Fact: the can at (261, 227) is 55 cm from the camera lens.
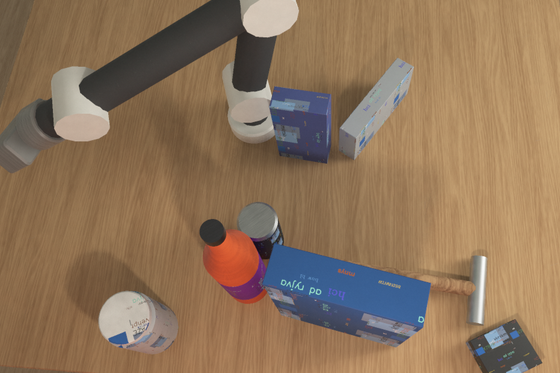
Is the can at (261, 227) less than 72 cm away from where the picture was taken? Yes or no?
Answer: Yes.
